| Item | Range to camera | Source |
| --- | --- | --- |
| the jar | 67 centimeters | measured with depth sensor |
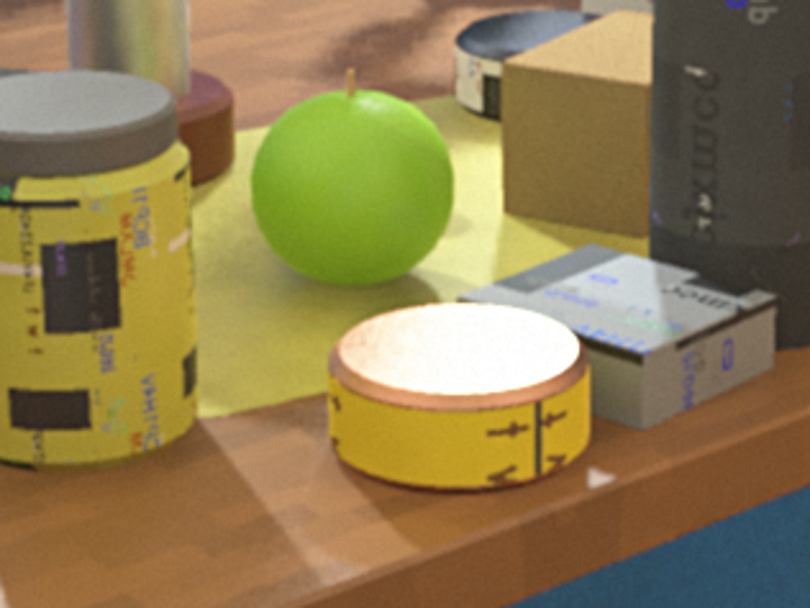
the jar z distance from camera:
67 centimeters
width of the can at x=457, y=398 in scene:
7 centimeters
